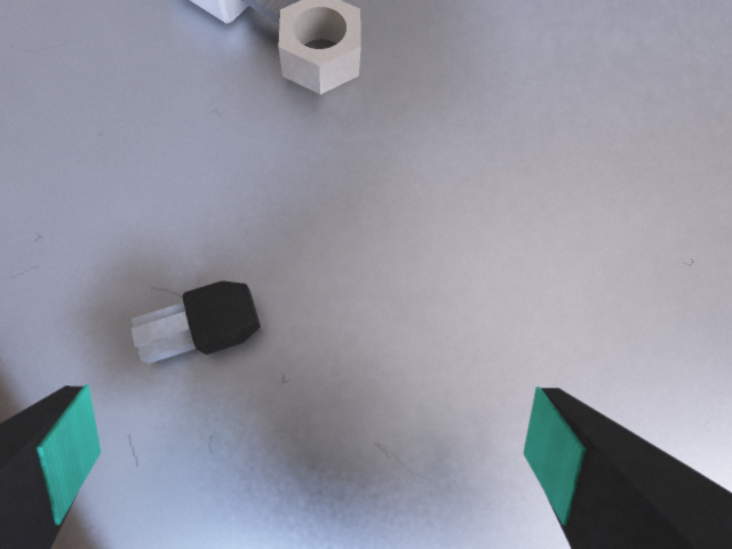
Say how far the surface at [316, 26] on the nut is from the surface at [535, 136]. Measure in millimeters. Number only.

81

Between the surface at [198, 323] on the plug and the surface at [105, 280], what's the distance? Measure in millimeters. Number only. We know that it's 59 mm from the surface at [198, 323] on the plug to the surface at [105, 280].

59

